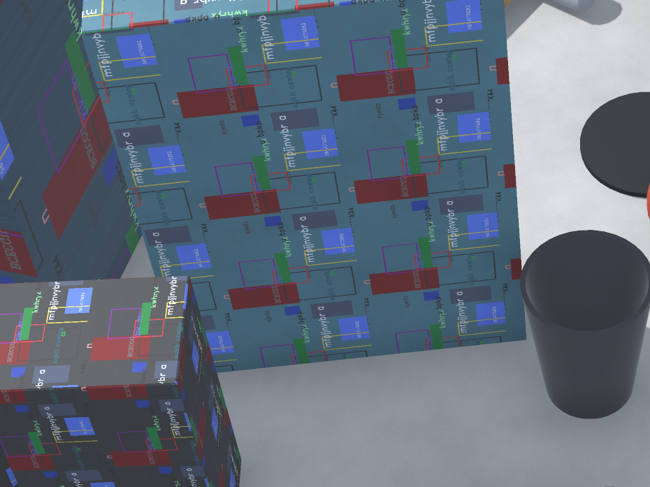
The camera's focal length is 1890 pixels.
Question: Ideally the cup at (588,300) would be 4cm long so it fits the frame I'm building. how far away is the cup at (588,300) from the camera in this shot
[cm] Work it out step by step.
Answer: Actual size ≈ 10.7 cm
Edge pixels: (560, 409), (598, 230)
Size in the image = sqrt((598 - 560)^2 + (409 - 230)^2) = 183 px
Distance from the camera = focal length * actual size / size in the image = 1890 * 10.7 / 183 = 110.5 cm
